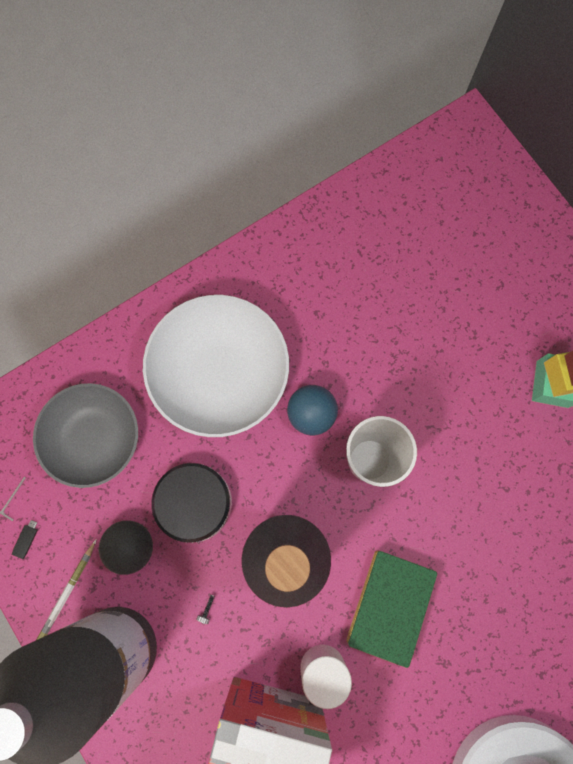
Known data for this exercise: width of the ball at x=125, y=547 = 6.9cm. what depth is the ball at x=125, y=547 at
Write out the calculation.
True size = 6.9 cm (your figure)
Edge pixels: (102, 535), (149, 559)
Apparent size = √((149 - 102)² + (559 - 535)²) = 53 px
Focal length ≈ 690 px
Distance from the camera = focal length × true size / apparent size = 690 × 6.9 / 53 = 89.8 cm
